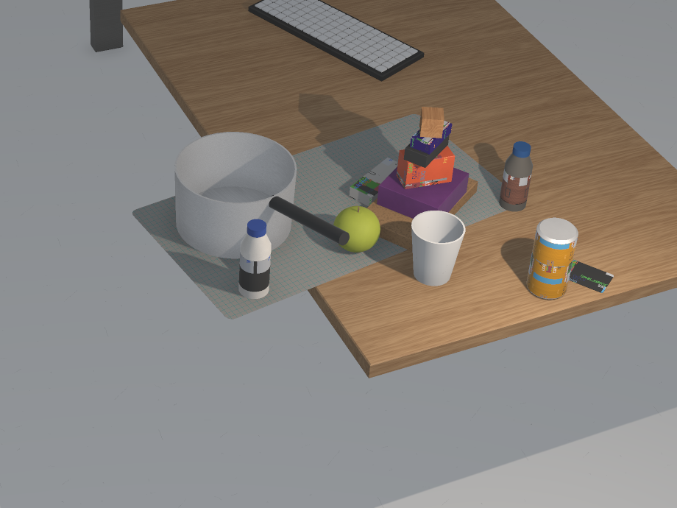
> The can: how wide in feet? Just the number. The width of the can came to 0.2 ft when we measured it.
0.2
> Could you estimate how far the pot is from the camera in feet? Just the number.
8.3
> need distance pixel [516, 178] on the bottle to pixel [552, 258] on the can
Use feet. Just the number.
0.7
